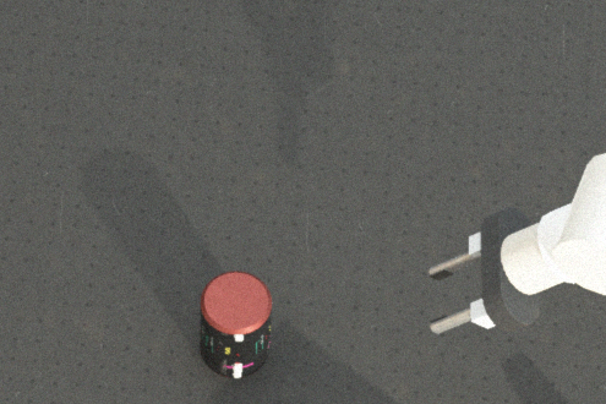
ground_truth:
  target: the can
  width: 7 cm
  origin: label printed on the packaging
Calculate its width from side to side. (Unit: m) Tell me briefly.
That's given as 0.07 m.

